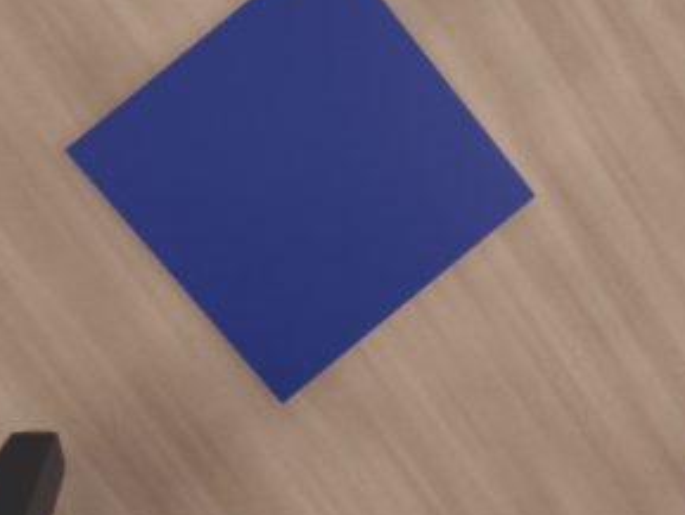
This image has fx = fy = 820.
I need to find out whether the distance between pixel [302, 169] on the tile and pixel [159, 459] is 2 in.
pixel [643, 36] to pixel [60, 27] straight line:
5 in
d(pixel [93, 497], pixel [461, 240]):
4 in
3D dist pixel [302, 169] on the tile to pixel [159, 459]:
3 in
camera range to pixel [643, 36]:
7 in
